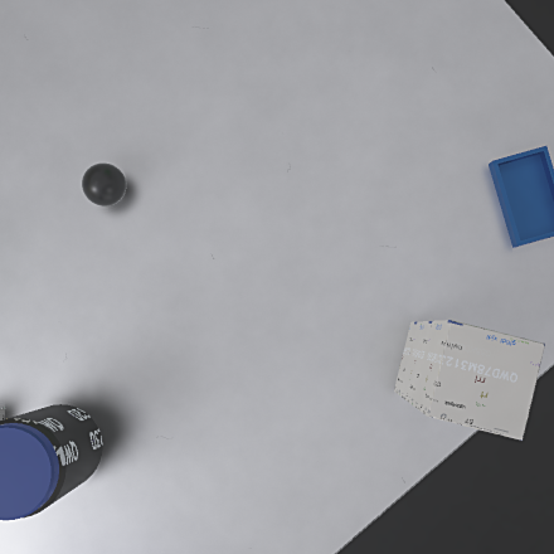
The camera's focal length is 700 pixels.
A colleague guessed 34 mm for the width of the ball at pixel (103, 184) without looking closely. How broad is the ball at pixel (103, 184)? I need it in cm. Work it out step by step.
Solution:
Depth ≈ 68.2 cm
Endpoints: (82, 184), (125, 184)
Size in pixels = 125 - 82 = 43 px
True size = depth * size in pixels / focal length = 68.2 * 43 / 700 = 4.2 cm
